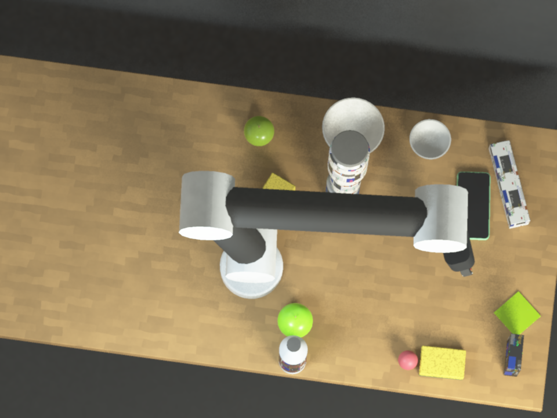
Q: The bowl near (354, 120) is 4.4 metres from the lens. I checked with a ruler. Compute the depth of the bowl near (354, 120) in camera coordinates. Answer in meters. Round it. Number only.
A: 4.4
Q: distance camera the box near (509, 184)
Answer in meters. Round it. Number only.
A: 4.3
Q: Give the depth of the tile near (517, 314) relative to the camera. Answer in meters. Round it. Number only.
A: 4.3
